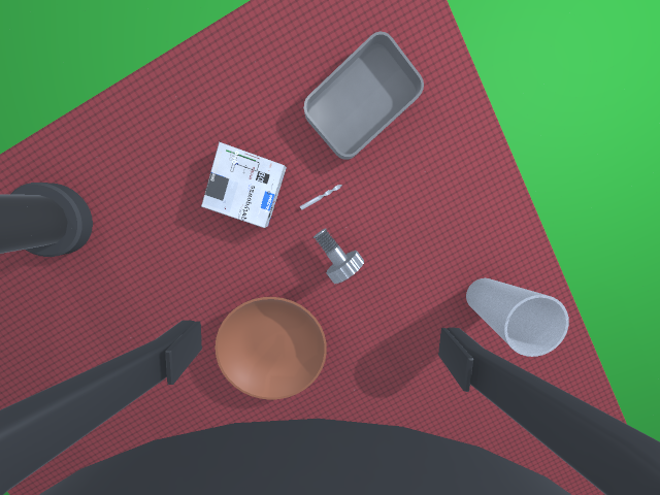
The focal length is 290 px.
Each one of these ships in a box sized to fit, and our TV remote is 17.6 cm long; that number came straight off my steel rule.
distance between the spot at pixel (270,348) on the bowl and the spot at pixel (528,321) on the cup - 32.9 cm
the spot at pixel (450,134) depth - 36.9 cm
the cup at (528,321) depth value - 35.2 cm
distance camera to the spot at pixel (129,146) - 35.7 cm
